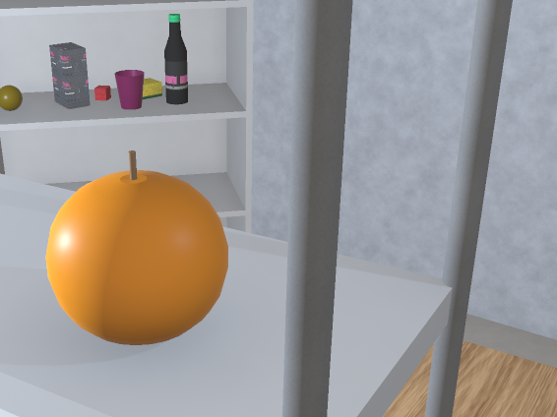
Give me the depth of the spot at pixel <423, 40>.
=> about 106 in
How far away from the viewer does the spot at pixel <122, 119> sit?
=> about 82 in
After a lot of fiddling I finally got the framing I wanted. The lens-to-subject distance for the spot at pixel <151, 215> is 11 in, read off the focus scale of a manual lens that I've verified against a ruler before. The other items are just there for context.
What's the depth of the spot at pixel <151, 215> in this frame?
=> 11 in
